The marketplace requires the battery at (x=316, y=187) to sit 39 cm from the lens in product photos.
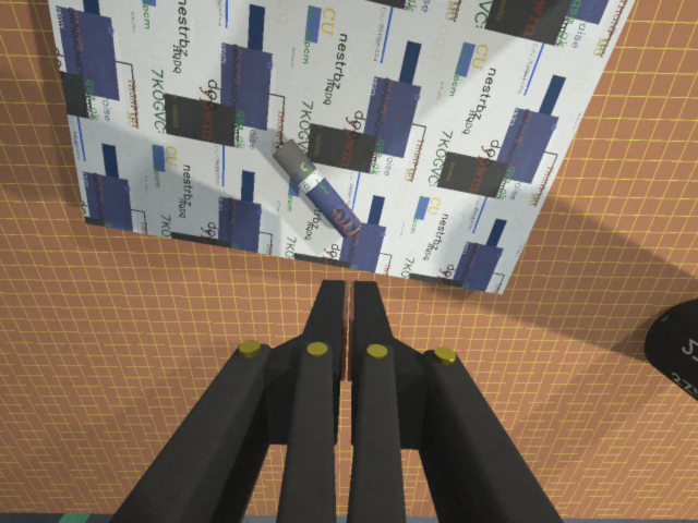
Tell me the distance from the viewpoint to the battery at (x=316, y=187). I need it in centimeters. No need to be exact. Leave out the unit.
12

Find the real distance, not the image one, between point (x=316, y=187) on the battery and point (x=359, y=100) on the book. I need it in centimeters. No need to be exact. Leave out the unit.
4

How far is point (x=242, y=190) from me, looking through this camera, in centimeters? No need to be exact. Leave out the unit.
13

